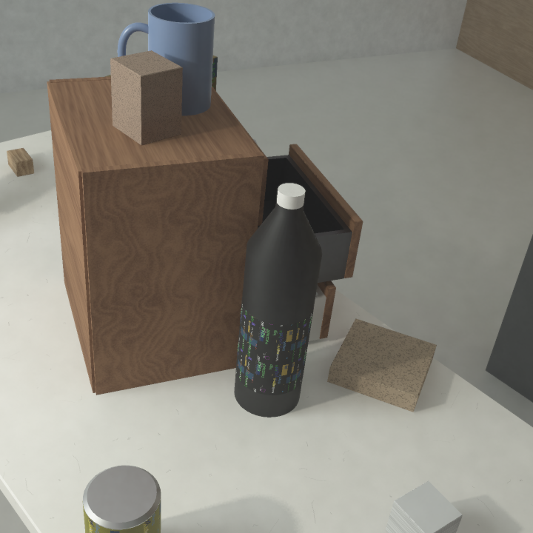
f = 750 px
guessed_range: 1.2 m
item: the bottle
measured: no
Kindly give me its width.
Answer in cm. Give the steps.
Distance from the camera ≈ 87.7 cm
Opposite edges: (242, 296), (314, 303)
Apparent span = √((314 − 242)² + (303 − 296)²) = 72 px
True span = distance from the camera × apparent span / focal length = 87.7 × 72 / 750 = 8.4 cm
